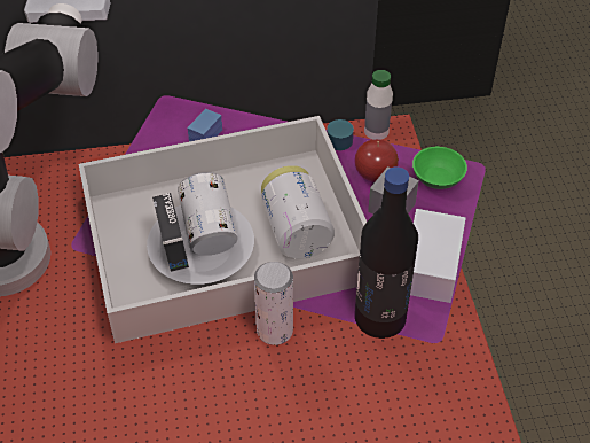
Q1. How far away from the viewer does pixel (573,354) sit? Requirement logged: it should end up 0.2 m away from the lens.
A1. Approx. 2.34 m

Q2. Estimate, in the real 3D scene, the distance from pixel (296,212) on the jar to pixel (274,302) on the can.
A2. Approx. 0.18 m

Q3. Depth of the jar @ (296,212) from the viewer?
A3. Approx. 1.42 m

